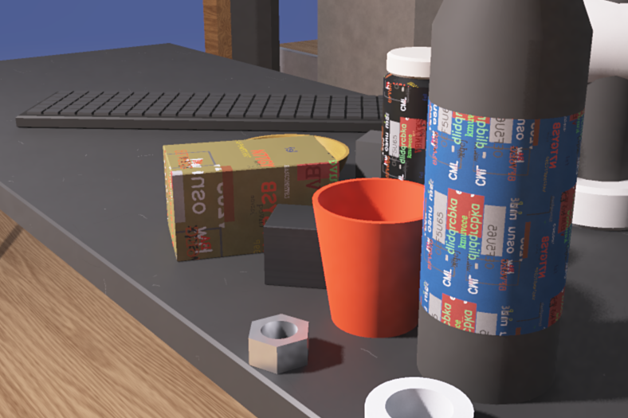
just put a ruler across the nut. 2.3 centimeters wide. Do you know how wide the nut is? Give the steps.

Physical size = 2.3 cm (given)
No estimate is needed, so the answer is 2.3 cm.
